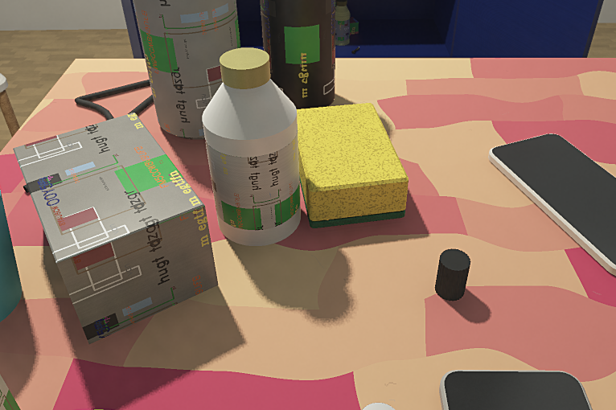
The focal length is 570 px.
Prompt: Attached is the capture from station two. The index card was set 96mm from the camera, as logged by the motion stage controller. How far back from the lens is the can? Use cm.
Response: The depth is 48.3 centimetres.

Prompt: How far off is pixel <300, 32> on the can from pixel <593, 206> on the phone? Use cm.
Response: That's roughly 26.7 centimetres.

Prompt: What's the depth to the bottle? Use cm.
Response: Depth: 35 centimetres.

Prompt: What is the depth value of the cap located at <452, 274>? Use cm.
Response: The camera is 34.4 centimetres from the cap located at <452, 274>.

